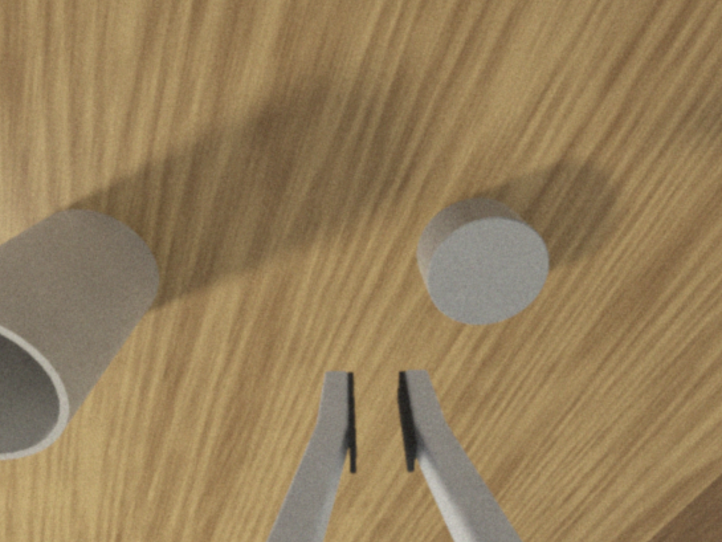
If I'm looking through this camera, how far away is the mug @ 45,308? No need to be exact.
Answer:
approx. 15 centimeters
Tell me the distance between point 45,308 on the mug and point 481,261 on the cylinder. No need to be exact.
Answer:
approx. 17 centimeters
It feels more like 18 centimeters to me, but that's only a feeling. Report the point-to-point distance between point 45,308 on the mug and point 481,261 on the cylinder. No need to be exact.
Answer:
approx. 17 centimeters
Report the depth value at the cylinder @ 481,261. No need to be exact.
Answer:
approx. 20 centimeters
